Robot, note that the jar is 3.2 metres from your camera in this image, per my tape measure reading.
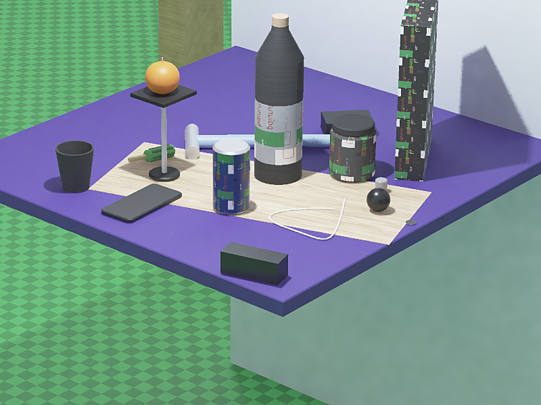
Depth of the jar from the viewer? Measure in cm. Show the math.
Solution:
Distance from the camera ≈ 320.0 cm (your figure)
Answer: 320.0 cm
